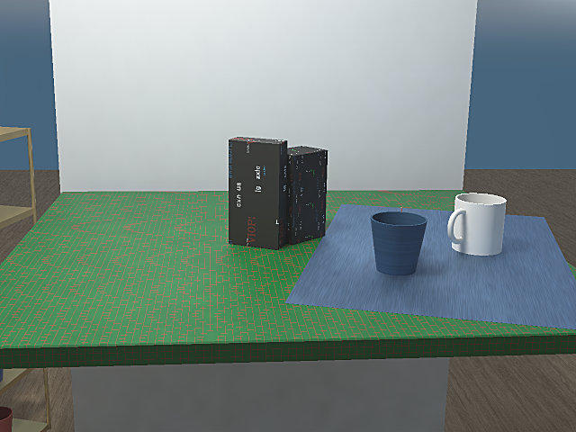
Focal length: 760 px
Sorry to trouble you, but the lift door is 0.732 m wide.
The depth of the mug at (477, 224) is 1.29 m.
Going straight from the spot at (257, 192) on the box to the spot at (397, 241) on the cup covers 0.268 m.
